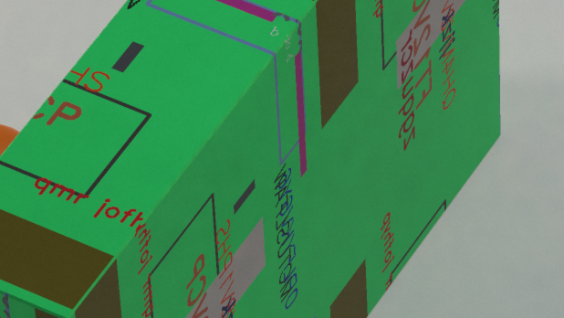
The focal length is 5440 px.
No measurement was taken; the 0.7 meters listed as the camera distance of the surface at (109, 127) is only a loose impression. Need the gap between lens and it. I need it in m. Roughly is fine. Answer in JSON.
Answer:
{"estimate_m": 1.9}
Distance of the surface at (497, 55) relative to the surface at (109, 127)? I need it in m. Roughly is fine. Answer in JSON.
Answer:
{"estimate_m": 0.3}
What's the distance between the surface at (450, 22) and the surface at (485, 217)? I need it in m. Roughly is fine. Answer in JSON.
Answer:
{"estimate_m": 0.1}
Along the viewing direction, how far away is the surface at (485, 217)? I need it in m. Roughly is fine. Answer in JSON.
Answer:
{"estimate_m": 2.1}
